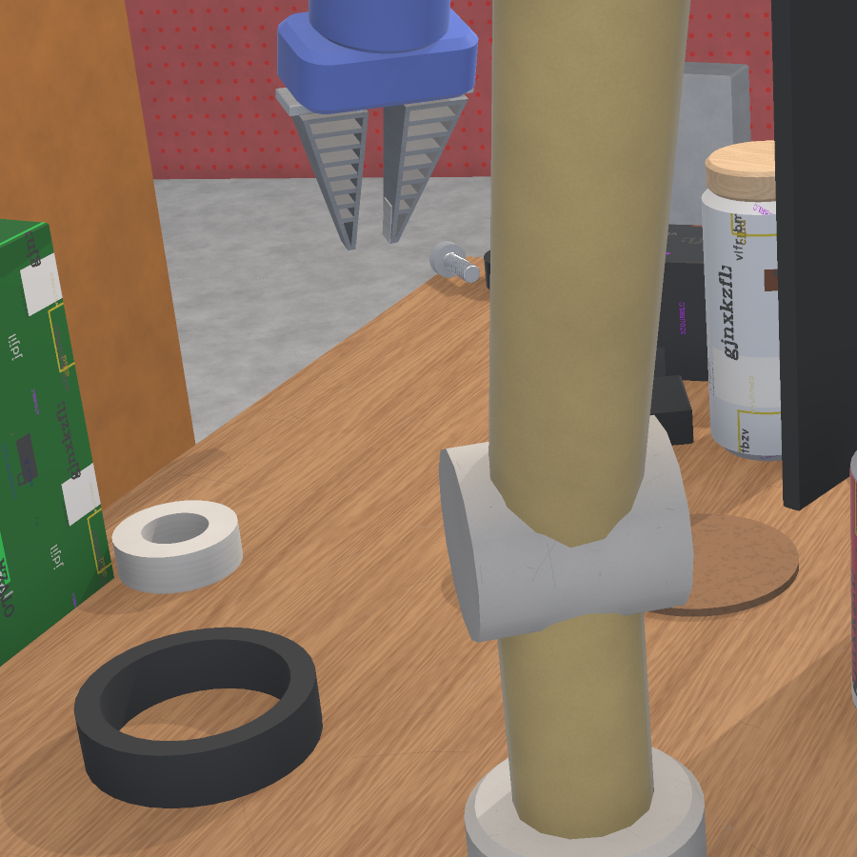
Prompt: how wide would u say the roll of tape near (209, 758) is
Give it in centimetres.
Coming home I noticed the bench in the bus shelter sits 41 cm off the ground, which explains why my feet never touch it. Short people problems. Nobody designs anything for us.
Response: I'd estimate 9.3 cm.

